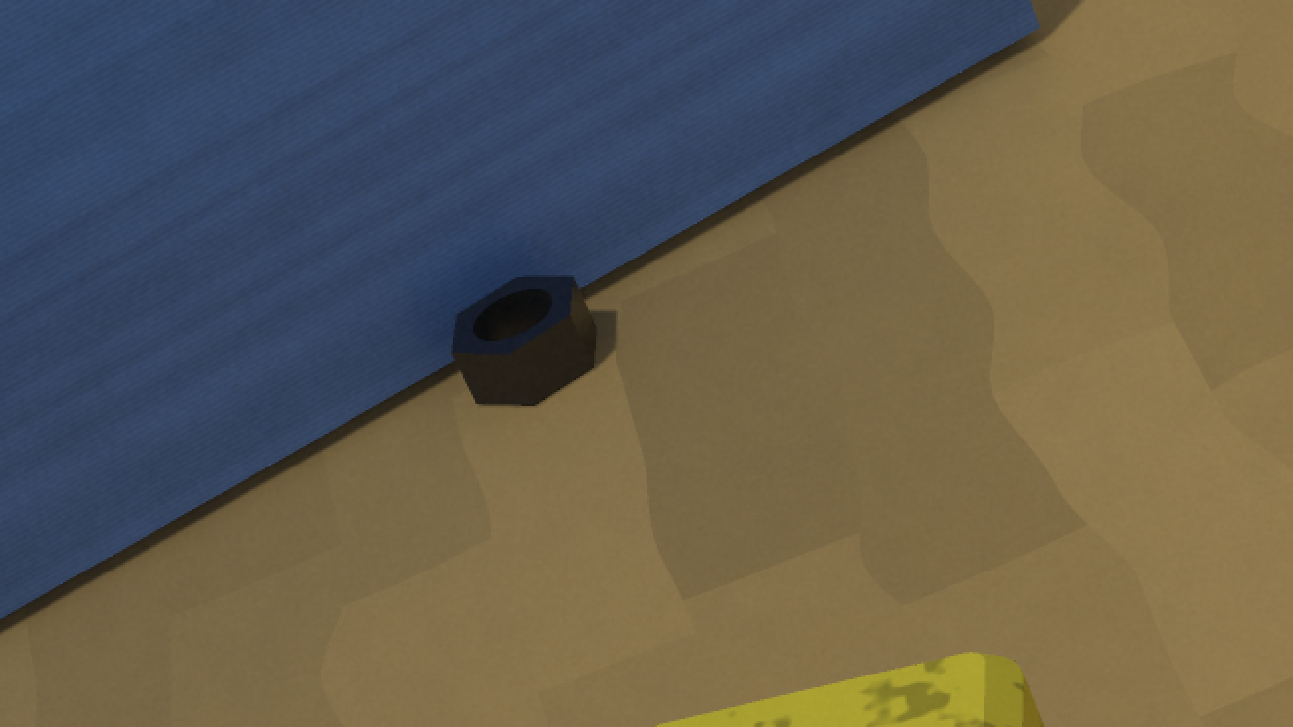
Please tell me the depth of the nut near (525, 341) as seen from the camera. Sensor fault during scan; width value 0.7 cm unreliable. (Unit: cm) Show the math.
True size ~ 1.4 cm
Edges: (463, 371), (588, 312)
Apparent size = sqrt((588 - 463)**2 + (371 - 312)**2) = 138 px
Focal length ~ 3580 px
Distance from the camera = focal length * true size / apparent size = 3580 * 1.4 / 138 = 36.3 cm
